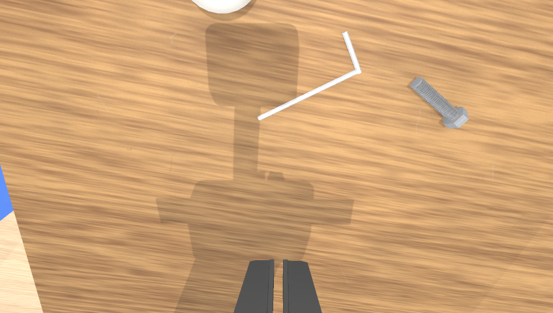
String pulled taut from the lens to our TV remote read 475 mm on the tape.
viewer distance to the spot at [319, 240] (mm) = 239
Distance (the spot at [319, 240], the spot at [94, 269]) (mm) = 199
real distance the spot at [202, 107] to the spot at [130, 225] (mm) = 121
